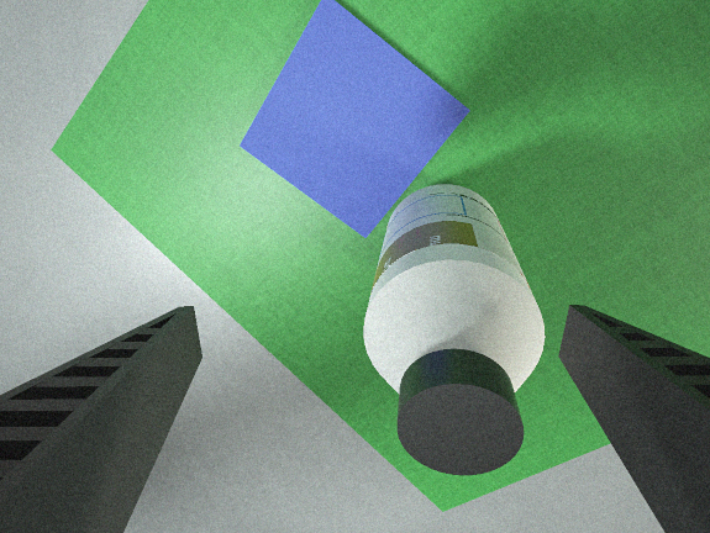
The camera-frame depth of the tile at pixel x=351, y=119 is 0.189m.
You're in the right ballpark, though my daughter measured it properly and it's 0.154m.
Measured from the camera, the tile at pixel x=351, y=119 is 0.154m away.
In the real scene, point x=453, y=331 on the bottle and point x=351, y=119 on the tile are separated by 0.096m, point to point.
